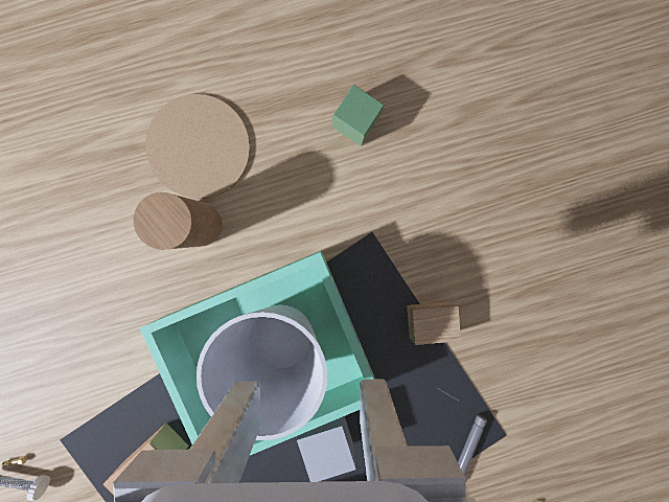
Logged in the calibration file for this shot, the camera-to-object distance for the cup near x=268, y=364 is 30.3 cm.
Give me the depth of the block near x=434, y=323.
~29 cm
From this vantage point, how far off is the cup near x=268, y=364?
30.3 cm
